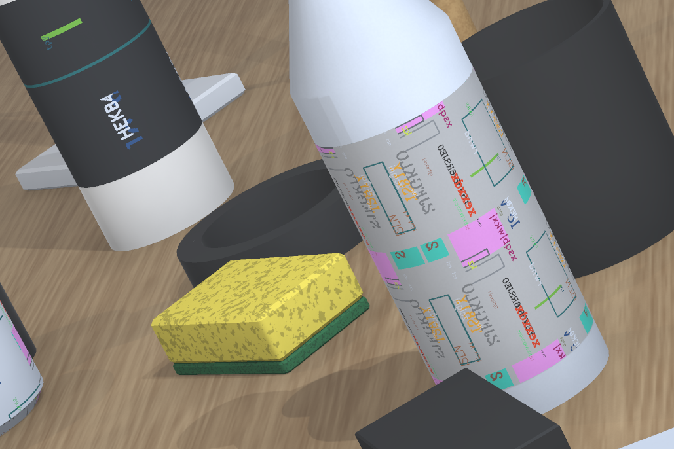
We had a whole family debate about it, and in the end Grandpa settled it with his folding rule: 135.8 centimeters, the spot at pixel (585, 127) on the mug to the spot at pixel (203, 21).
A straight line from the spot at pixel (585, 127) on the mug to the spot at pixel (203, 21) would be 135.8 centimeters long.
